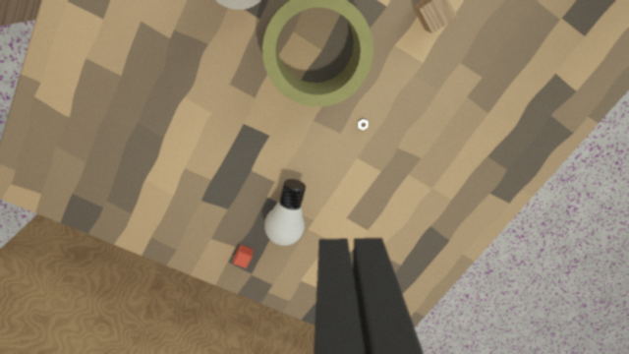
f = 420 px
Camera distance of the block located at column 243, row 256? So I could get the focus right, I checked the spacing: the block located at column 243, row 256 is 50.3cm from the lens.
The distance from the camera to the block located at column 243, row 256 is 50.3cm.
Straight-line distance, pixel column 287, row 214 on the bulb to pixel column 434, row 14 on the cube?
Measured in 3D, the distance from pixel column 287, row 214 on the bulb to pixel column 434, row 14 on the cube is 24.8cm.
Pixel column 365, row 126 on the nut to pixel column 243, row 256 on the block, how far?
From pixel column 365, row 126 on the nut to pixel column 243, row 256 on the block it is 21.2cm.
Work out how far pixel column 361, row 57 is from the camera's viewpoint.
Pixel column 361, row 57 is at a depth of 37.6cm.
